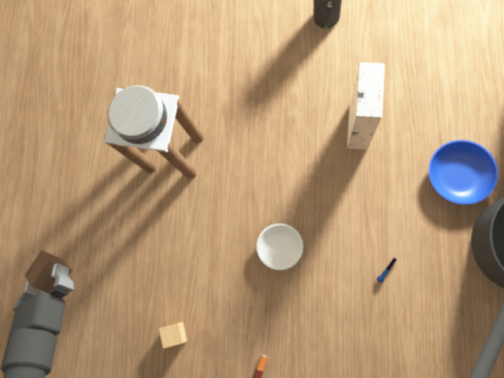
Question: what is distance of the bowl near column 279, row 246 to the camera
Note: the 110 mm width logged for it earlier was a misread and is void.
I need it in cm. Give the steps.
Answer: Physical size ≈ 8.1 cm
Endpoints: (259, 236), (300, 256)
Size in the image = √((300 - 259)² + (256 - 236)²) = 46 px
Focal length ≈ 470 px
Depth = focal length · physical size / size in the image = 470 · 8.1 / 46 = 82.8 cm
